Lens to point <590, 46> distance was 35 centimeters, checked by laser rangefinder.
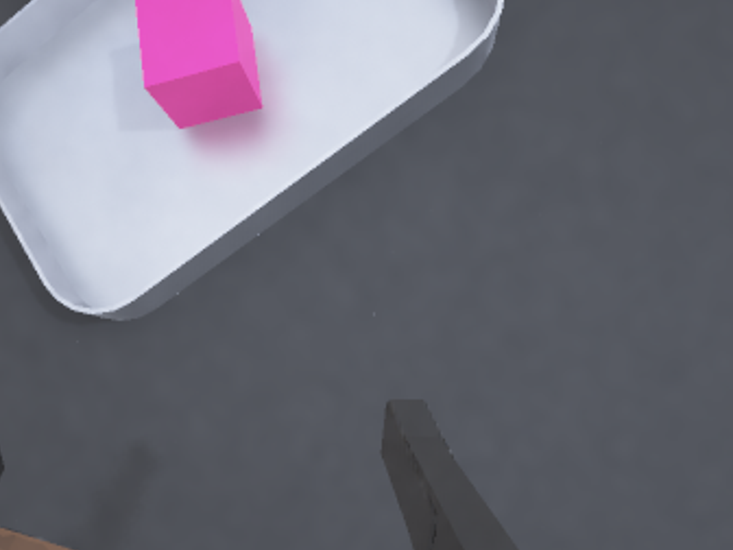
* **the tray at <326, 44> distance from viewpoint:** 36 centimeters
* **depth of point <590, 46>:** 35 centimeters
